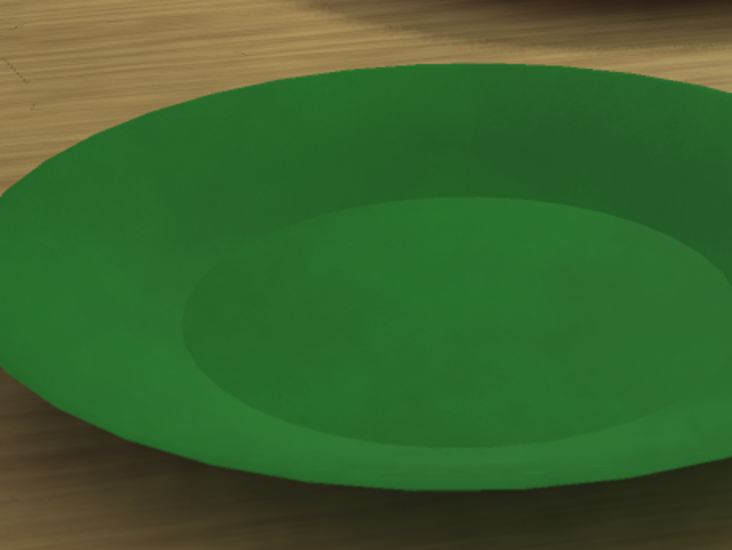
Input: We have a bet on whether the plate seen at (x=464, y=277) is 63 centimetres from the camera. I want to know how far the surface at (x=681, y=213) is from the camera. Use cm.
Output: I'd estimate 50.7 centimetres.
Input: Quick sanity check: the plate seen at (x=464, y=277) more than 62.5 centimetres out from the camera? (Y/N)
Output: N
